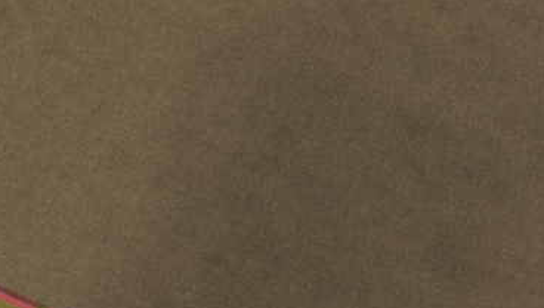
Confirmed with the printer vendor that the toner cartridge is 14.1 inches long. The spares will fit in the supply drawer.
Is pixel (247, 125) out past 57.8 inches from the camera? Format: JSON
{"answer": false}
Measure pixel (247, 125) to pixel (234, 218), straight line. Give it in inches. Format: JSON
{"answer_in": 7.5}
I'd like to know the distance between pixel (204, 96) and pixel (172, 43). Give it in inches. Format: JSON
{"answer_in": 5.3}
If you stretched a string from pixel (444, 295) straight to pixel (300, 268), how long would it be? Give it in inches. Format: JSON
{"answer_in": 10}
